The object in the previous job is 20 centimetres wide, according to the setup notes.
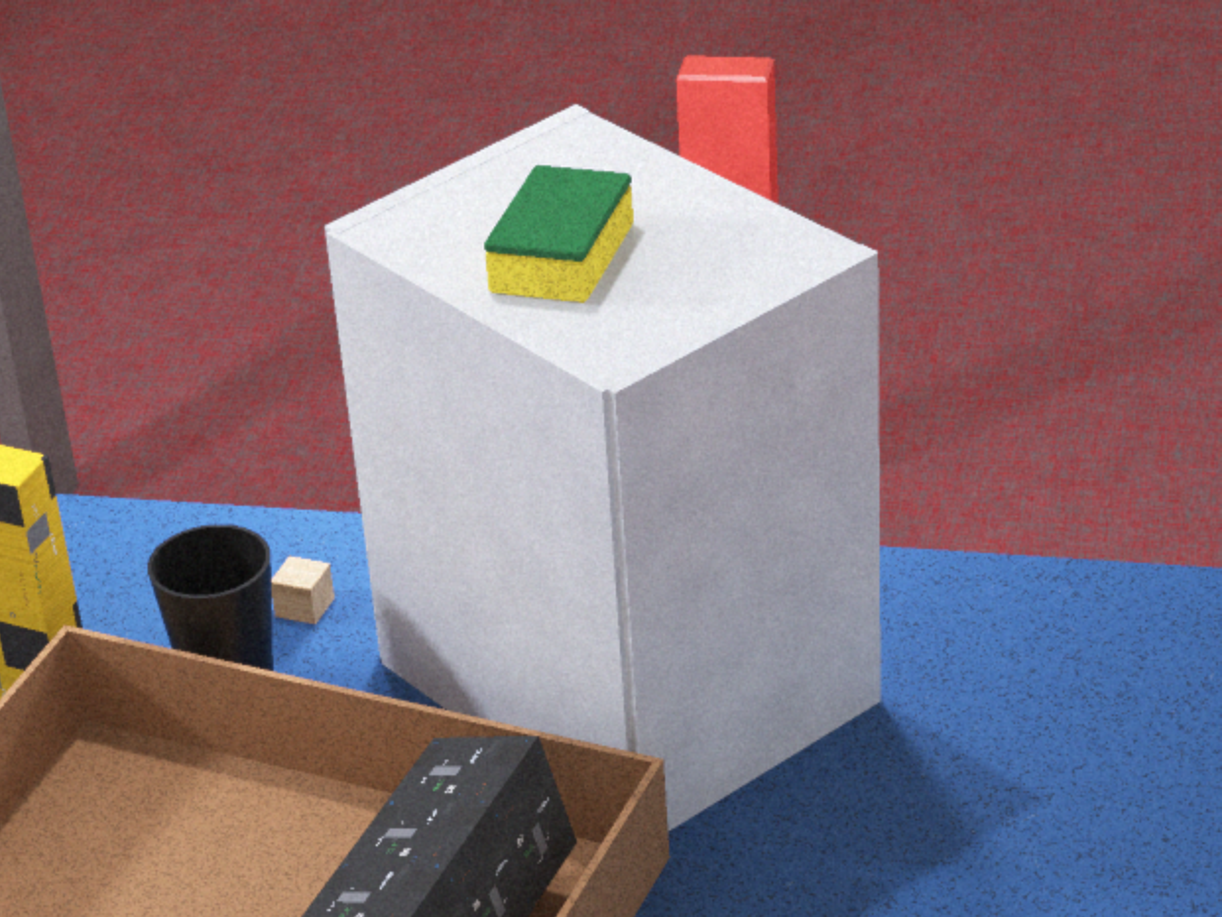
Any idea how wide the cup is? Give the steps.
Distance ≈ 195.0 cm
Edge pixels: (157, 599), (271, 596)
Span in the image = √((271 - 157)² + (599 - 596)²) = 114 px
Focal length ≈ 3190 px
Real span = distance · span in the image / focal length = 195.0 · 114 / 3190 = 7.0 cm
